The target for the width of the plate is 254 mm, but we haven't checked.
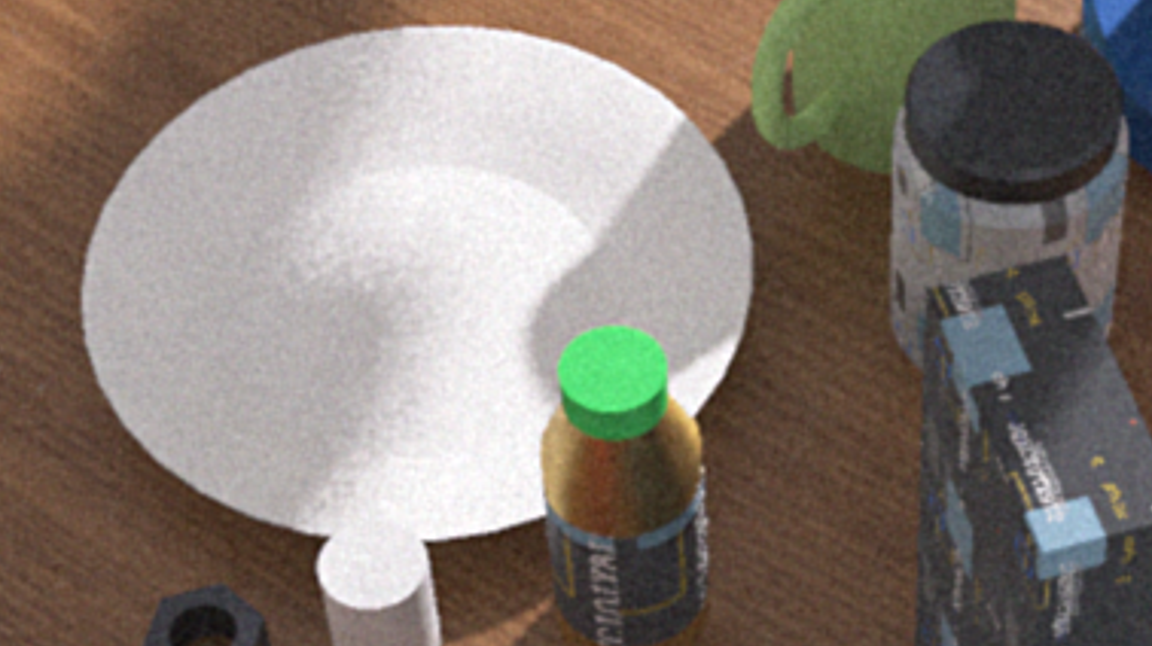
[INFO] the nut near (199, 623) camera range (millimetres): 1049
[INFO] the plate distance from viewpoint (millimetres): 1133
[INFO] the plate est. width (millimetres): 210
